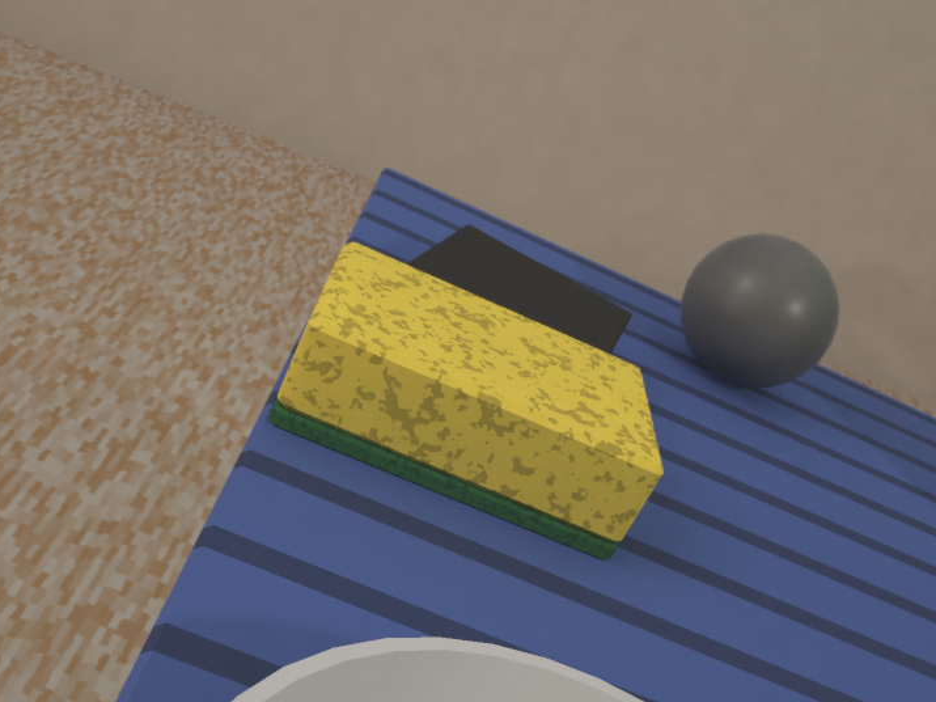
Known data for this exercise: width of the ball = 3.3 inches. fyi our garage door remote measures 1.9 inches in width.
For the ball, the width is 3.3 inches.
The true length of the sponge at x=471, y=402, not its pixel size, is 5.3 inches.
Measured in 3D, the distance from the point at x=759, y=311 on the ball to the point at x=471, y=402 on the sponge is 10.2 inches.
